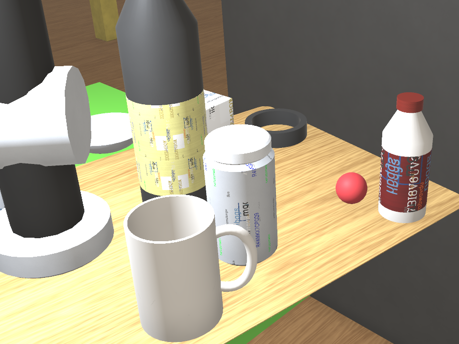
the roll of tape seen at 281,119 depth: 99 cm.
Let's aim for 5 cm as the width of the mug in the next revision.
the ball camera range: 75 cm.
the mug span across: 11 cm.
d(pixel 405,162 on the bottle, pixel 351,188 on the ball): 8 cm.
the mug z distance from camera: 53 cm.
